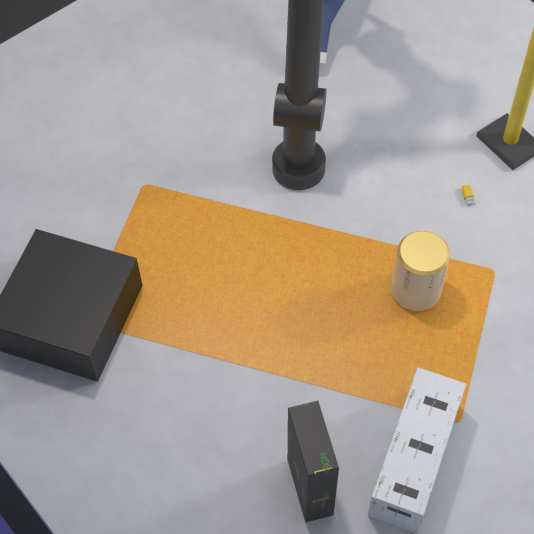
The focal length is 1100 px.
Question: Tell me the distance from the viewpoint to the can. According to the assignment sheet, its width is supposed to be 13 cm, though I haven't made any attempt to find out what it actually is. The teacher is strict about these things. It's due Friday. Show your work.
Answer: True size ≈ 7.1 cm
Edge pixels: (394, 265), (444, 275)
Size in pixels = √((444 - 394)² + (275 - 265)²) = 51 px
Distance from the camera = focal length × true size / size in pixels = 1100 × 7.1 / 51 = 153.1 cm
